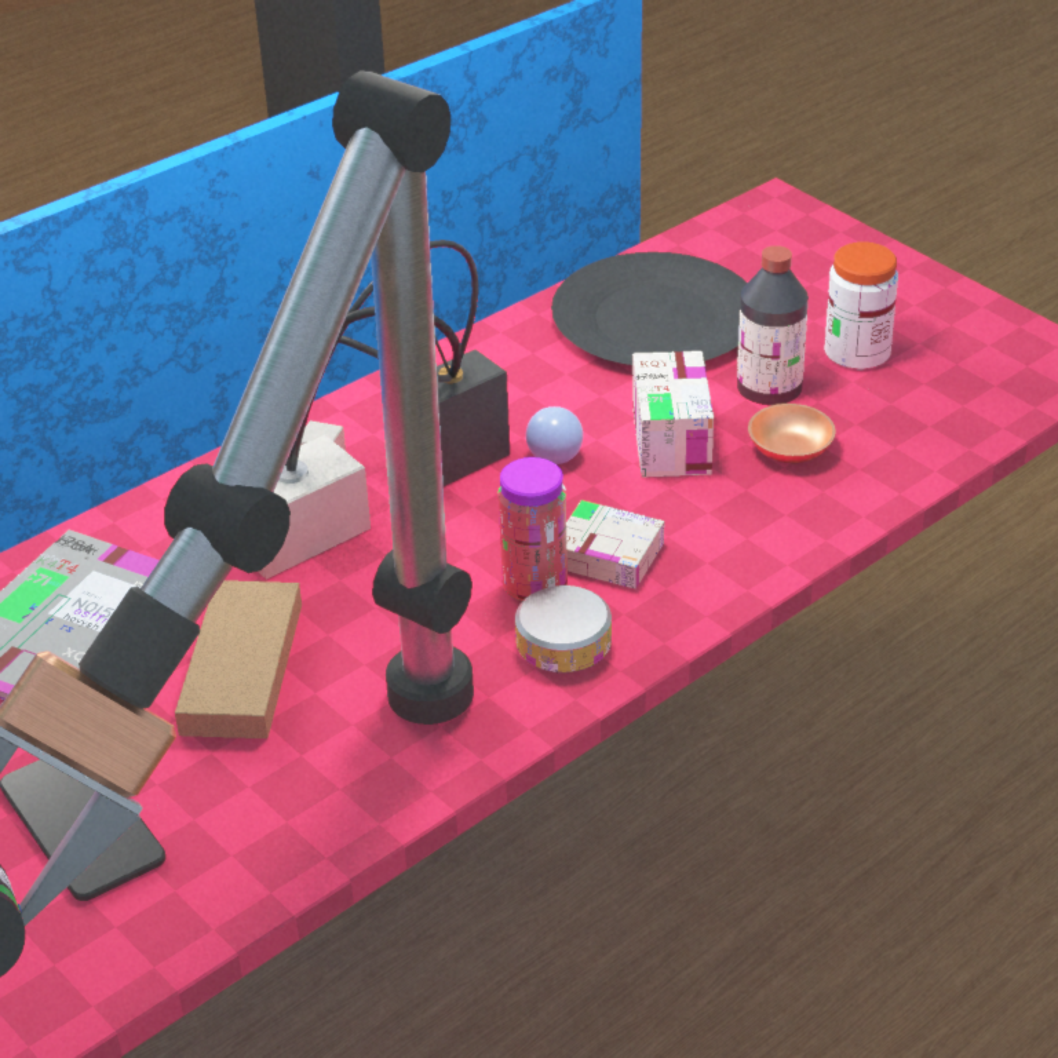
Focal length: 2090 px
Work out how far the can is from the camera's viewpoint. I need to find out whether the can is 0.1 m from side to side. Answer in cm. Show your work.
Real size ≈ 8.3 cm
Endpoints: (515, 628), (610, 628)
Apparent size = 610 - 515 = 95 px
Depth = focal length · real size / apparent size = 2090 · 8.3 / 95 = 182.6 cm
